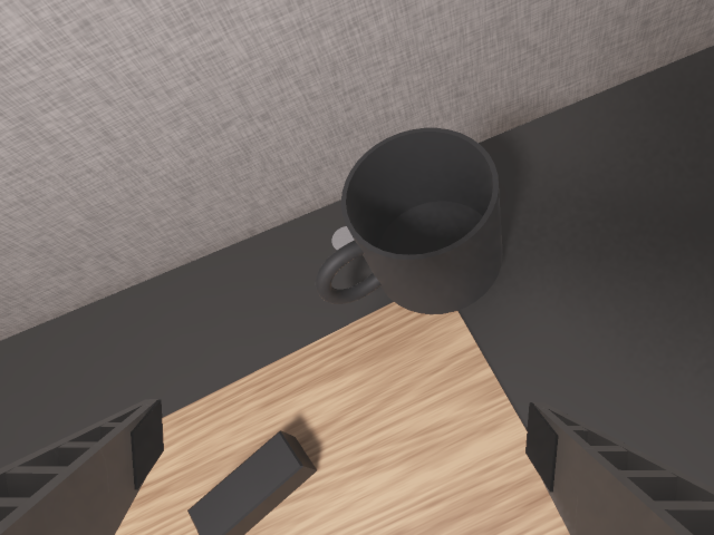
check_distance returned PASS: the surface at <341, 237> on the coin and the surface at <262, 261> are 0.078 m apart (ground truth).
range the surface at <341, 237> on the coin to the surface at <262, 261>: 0.078 m
